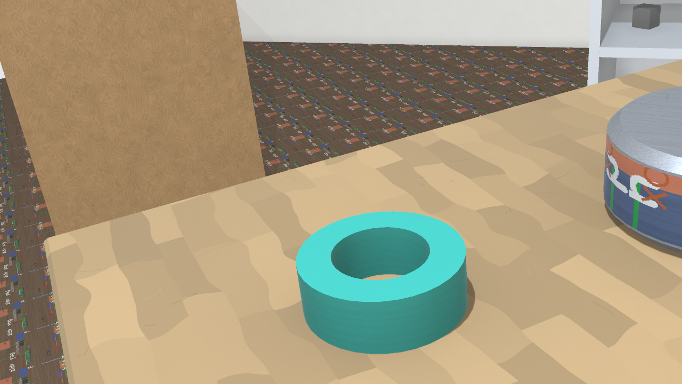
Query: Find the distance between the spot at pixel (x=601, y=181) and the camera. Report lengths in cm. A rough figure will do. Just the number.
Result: 31
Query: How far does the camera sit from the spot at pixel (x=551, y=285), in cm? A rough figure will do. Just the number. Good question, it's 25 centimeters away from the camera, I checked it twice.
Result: 25
